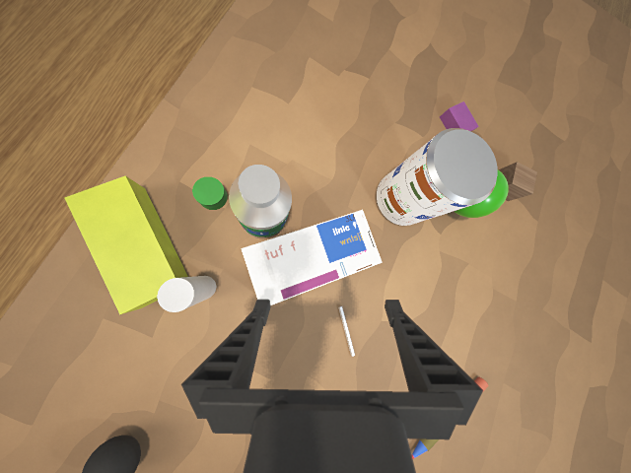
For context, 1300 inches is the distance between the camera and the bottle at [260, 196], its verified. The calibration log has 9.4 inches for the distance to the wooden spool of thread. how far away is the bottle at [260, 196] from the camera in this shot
Roughly 6.8 inches. The 1300 inches figure must have the wrong number or unit.
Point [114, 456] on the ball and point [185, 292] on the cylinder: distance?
Approximately 6.2 inches
